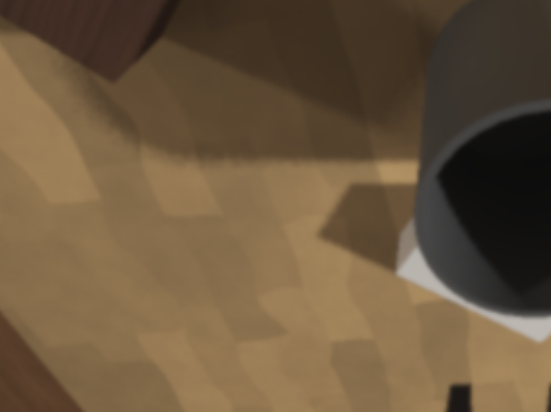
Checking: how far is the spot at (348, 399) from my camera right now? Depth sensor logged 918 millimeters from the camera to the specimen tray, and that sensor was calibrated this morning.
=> 419 millimeters
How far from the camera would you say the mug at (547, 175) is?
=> 265 millimeters
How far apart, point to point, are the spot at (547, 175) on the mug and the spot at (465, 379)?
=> 176 millimeters
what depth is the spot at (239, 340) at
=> 405 millimeters
